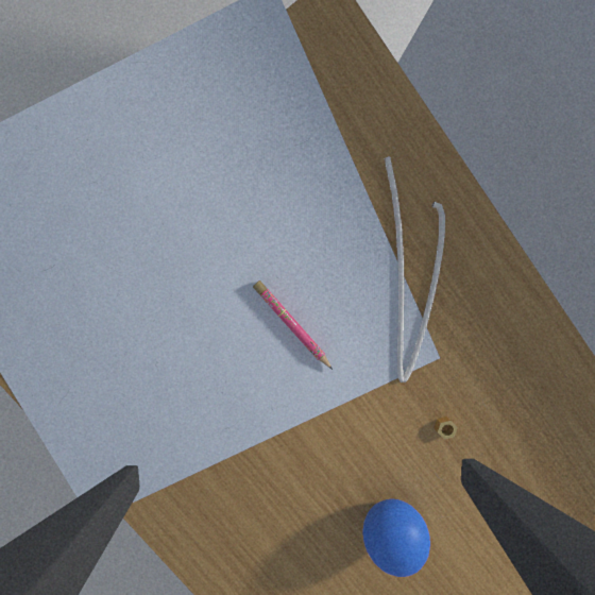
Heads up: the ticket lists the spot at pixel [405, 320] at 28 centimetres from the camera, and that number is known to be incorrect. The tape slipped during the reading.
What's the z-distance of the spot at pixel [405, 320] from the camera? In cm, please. 37.6 cm
